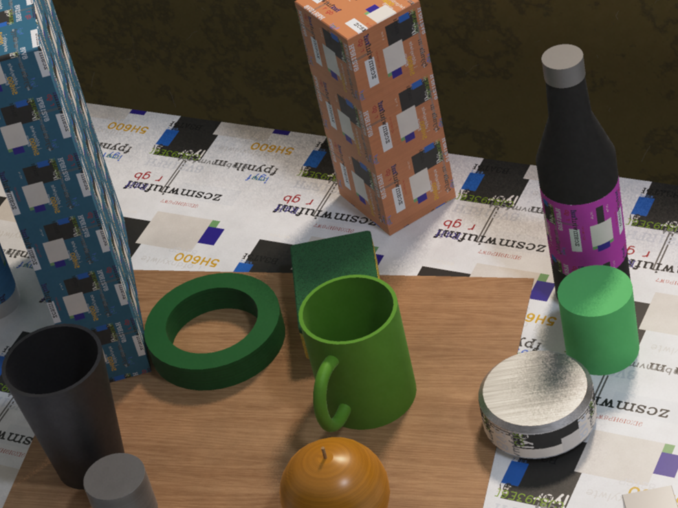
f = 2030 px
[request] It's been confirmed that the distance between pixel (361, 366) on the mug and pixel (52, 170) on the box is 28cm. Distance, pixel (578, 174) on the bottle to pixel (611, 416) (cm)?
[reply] It comes to 19cm.
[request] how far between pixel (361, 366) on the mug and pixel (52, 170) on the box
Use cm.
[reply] 28cm
